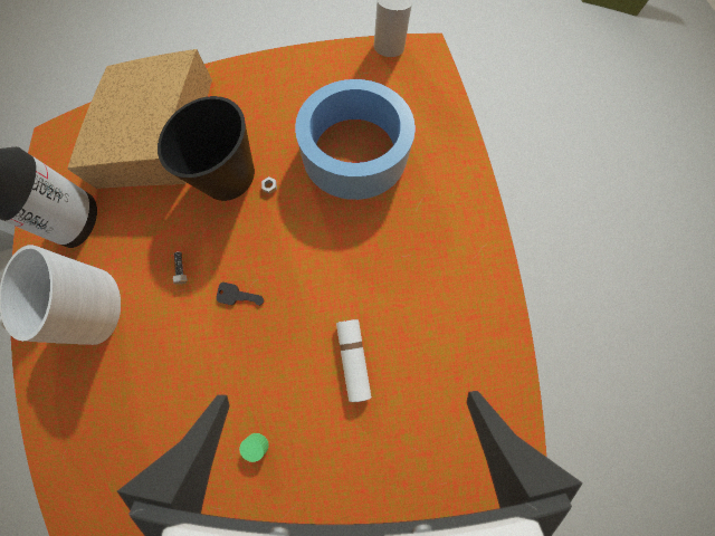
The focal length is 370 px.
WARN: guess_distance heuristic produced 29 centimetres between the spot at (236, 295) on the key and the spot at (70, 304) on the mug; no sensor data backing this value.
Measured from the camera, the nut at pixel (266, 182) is 32.4 centimetres away.
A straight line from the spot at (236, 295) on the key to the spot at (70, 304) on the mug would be 14.5 centimetres long.
